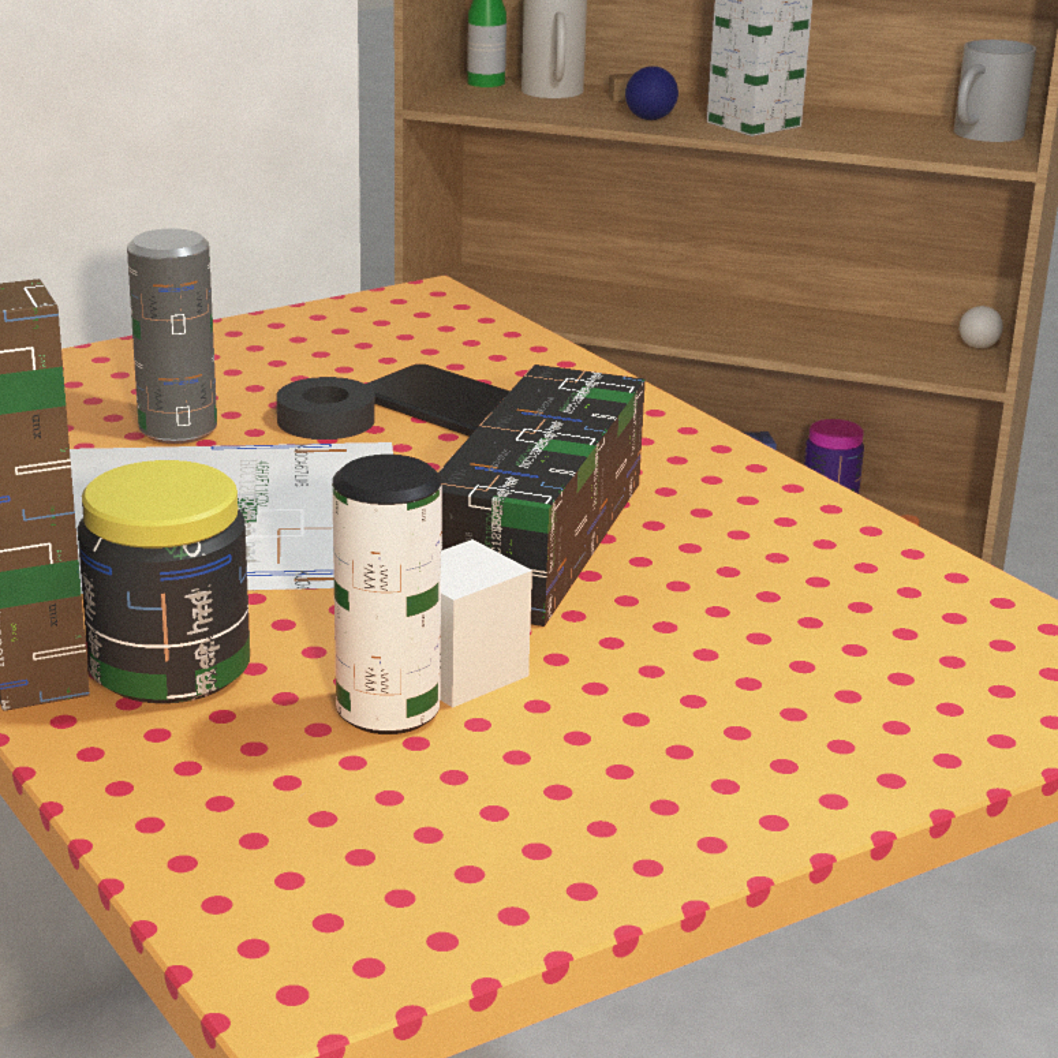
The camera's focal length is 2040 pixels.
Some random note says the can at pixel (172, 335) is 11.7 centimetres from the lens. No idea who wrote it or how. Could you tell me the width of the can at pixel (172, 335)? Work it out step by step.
Distance from the camera ≈ 132.7 cm
Edge pixels: (132, 337), (211, 334)
Span in the image = √((211 − 132)² + (337 − 334)²) = 79 px
True span = distance from the camera × span in the image / focal length = 132.7 × 79 / 2040 = 5.1 cm
